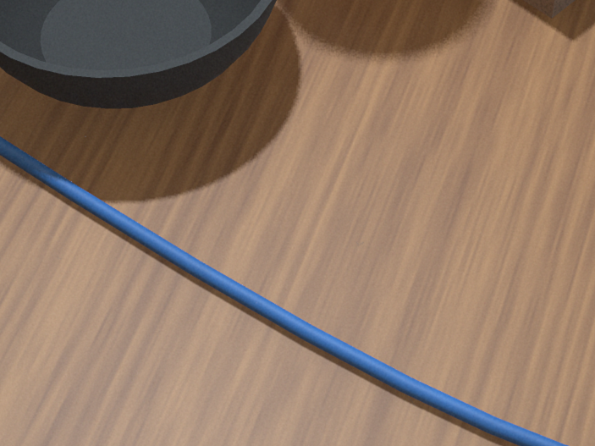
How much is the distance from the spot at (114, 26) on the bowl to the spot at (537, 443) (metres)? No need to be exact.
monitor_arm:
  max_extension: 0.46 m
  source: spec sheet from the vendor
approx. 0.2 m
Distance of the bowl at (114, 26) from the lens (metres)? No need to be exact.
approx. 0.55 m
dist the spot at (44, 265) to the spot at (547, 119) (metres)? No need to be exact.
approx. 0.16 m
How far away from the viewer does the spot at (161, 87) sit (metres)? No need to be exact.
approx. 0.5 m
